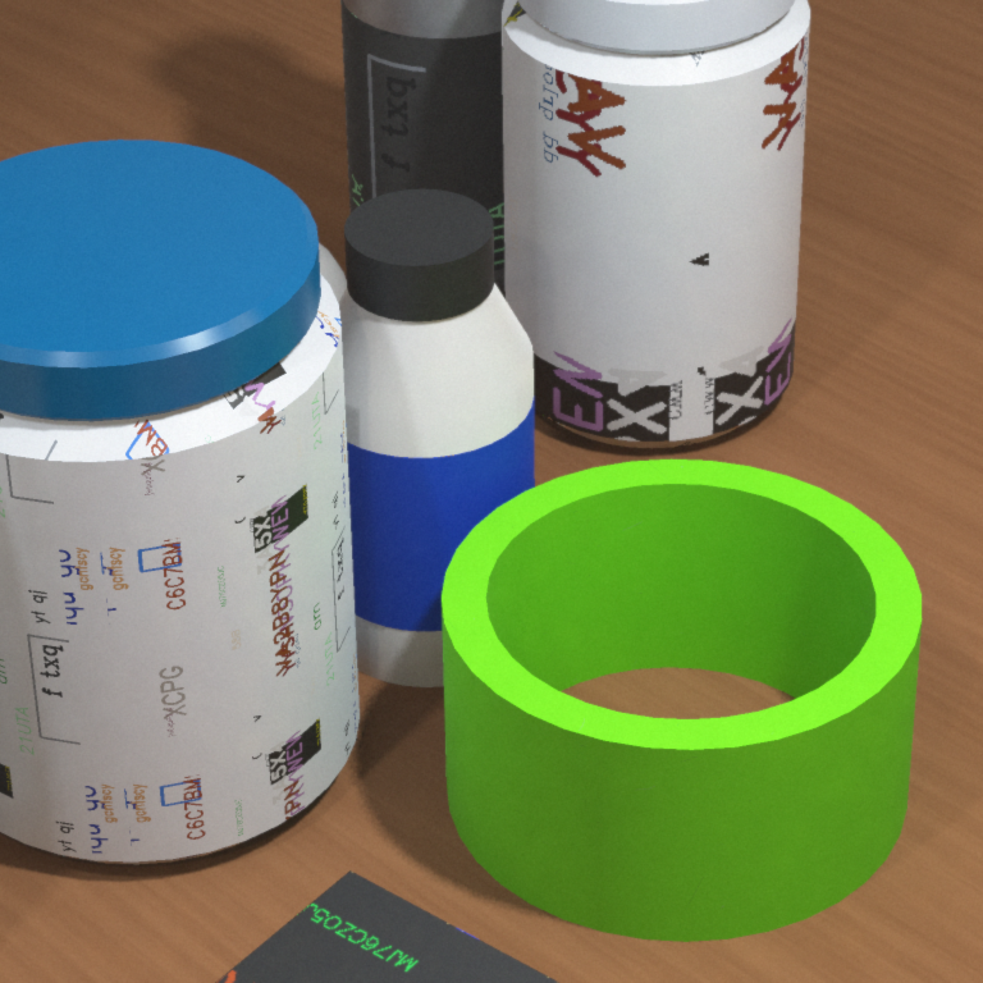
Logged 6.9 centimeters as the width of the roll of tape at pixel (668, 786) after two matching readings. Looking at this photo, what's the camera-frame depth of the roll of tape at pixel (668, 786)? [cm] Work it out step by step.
True size = 6.9 cm (given)
Opposite edges: (444, 700), (914, 700)
Size in pixels = 914 - 444 = 470 px
Focal length ≈ 3310 px
Depth = focal length × true size / size in pixels = 3310 × 6.9 / 470 = 48.6 cm
